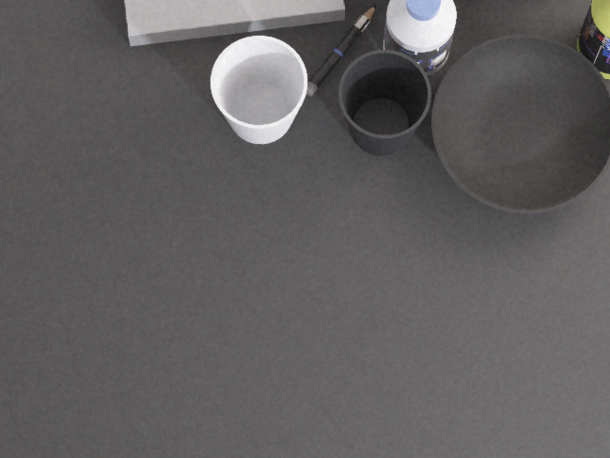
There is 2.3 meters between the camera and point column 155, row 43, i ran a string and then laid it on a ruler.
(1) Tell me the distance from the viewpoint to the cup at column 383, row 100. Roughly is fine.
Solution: ~2.3 meters
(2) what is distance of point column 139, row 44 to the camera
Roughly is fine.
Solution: ~2.3 meters
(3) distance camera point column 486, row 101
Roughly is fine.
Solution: ~2.3 meters
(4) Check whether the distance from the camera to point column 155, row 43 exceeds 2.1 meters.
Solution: yep
